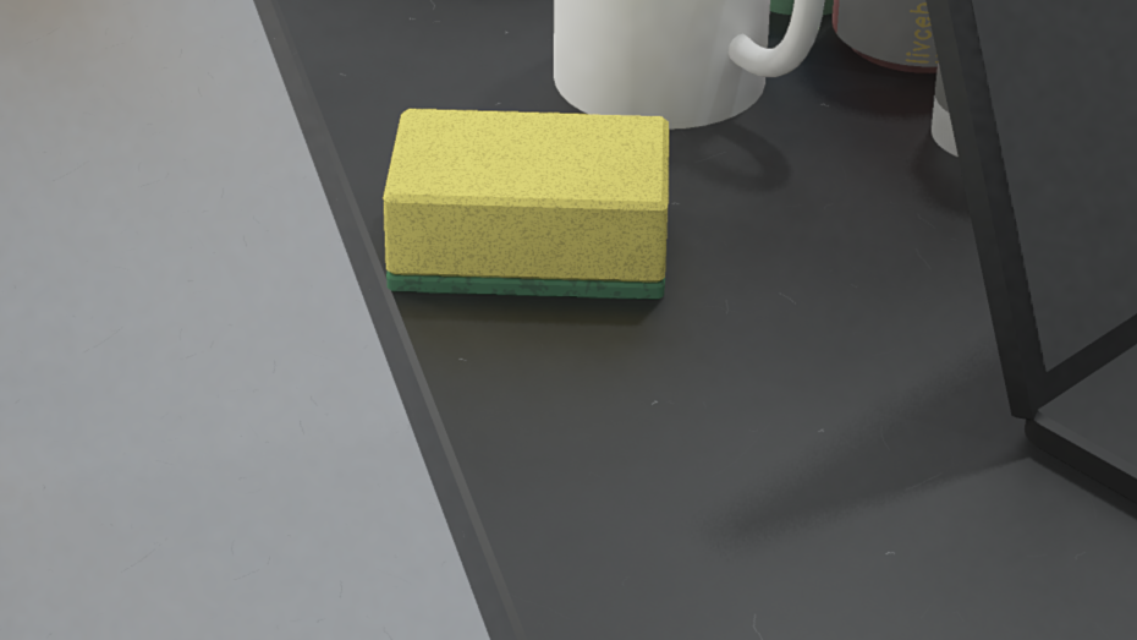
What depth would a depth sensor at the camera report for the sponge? 71.1cm
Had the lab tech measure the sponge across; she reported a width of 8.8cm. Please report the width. 8.8cm
